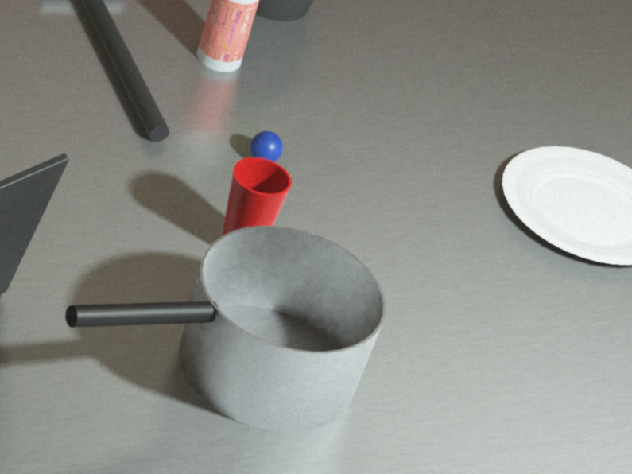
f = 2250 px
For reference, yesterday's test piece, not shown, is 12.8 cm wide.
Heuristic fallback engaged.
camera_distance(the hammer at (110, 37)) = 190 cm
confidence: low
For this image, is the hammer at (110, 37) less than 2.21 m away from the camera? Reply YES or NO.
NO
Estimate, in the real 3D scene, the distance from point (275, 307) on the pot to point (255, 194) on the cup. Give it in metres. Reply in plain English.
Close to 0.13 m.
